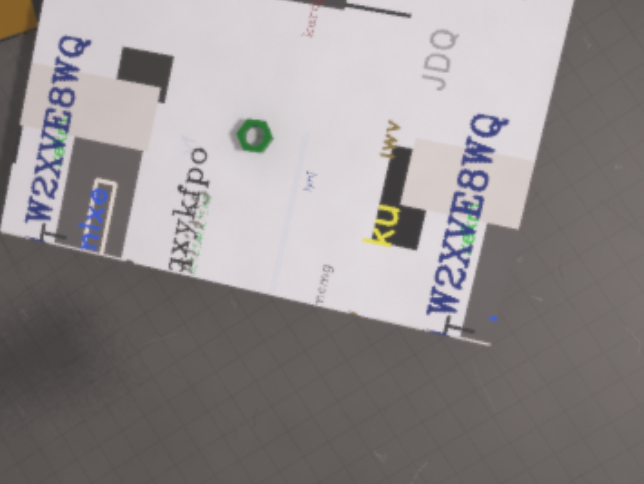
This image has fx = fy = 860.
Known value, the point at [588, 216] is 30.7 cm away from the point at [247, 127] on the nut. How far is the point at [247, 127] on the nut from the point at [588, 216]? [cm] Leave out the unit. 30.7
